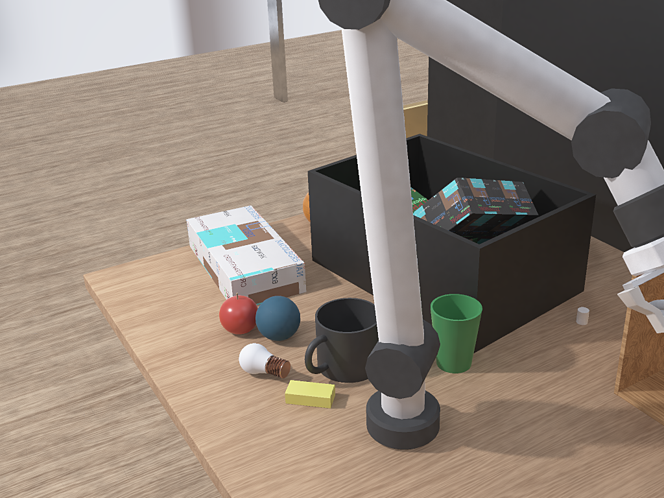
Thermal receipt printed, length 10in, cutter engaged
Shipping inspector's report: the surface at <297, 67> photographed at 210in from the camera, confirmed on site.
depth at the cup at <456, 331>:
42.8in
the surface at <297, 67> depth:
210in
